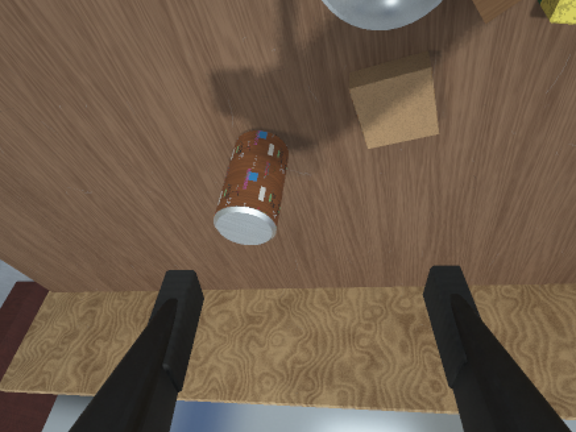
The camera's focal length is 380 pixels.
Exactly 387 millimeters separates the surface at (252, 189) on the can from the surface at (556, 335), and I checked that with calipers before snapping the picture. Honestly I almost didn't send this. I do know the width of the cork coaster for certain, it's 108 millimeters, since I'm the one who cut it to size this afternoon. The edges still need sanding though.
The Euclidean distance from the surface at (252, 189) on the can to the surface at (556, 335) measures 387 millimeters.
